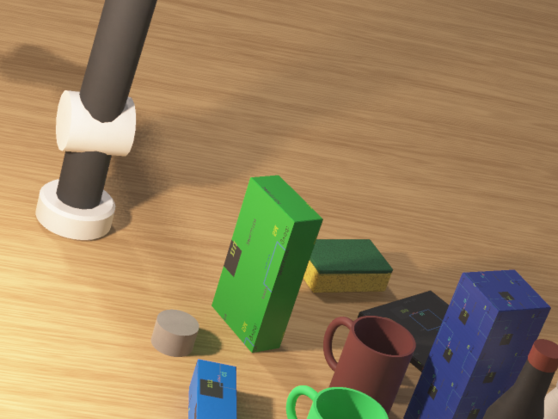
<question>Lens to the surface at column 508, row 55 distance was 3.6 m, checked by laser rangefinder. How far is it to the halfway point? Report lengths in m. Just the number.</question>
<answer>1.8</answer>
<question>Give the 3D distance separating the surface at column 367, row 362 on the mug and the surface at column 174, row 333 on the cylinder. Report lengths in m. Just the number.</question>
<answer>0.29</answer>
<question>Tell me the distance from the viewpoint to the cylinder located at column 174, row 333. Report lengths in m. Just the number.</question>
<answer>2.12</answer>
